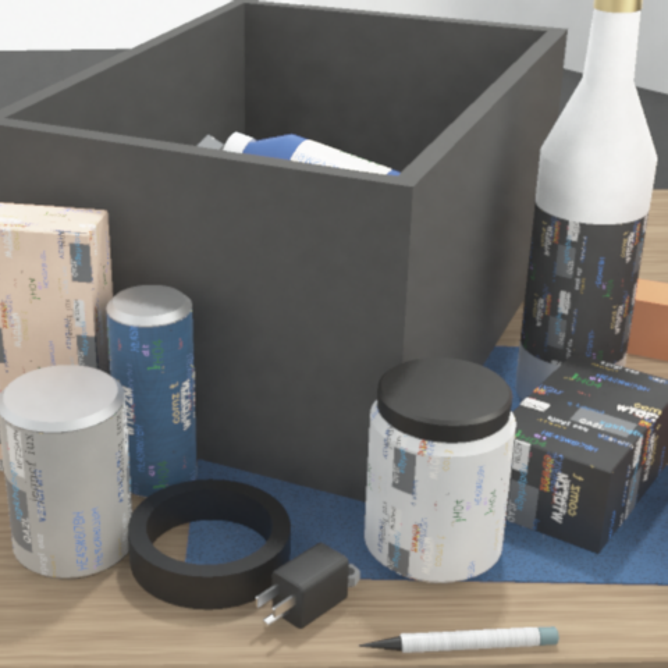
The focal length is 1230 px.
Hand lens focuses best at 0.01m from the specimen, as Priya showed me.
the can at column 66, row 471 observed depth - 0.7m
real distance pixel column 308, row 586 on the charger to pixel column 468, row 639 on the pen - 0.09m
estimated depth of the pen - 0.67m
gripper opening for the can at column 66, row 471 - 0.07m
